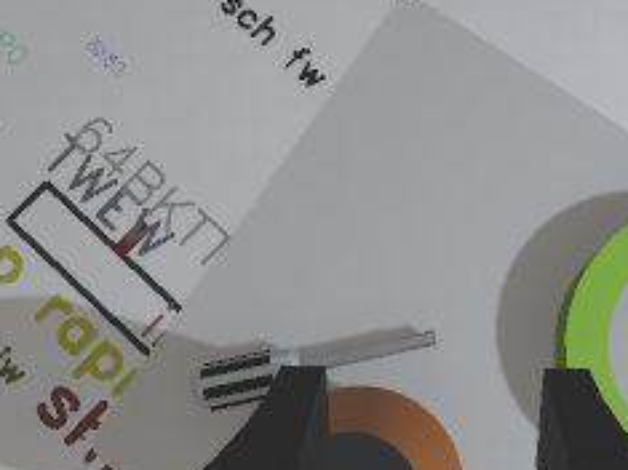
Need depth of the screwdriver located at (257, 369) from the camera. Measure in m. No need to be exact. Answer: 0.3 m.
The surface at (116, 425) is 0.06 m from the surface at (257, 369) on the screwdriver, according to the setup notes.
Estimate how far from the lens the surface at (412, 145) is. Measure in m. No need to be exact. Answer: 0.33 m.
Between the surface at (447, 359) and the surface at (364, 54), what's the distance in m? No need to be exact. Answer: 0.12 m.
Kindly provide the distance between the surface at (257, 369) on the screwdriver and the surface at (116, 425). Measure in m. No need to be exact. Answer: 0.06 m.
